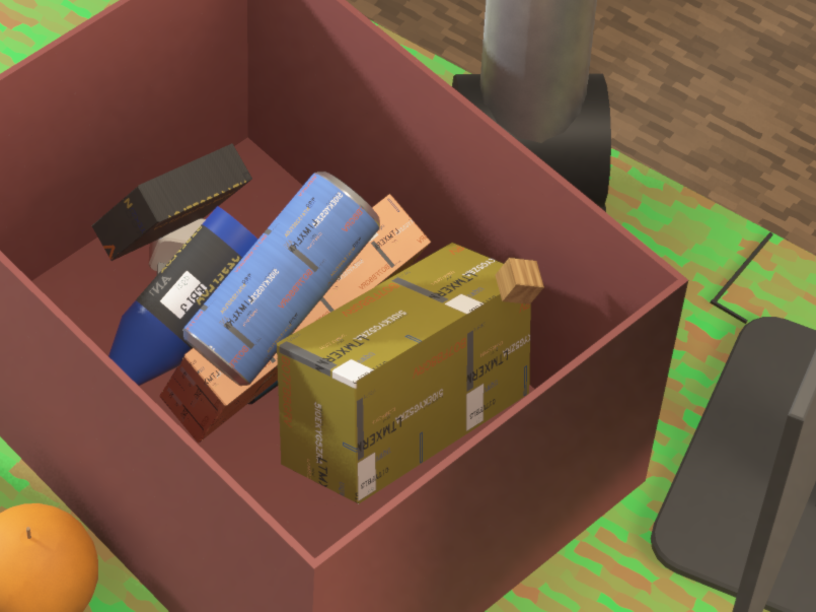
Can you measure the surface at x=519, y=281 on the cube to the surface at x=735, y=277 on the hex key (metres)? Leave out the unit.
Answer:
0.28
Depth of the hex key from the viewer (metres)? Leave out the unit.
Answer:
1.8
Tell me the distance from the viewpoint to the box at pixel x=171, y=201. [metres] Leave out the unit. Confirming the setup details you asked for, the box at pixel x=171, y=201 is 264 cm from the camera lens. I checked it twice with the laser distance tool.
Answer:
2.64
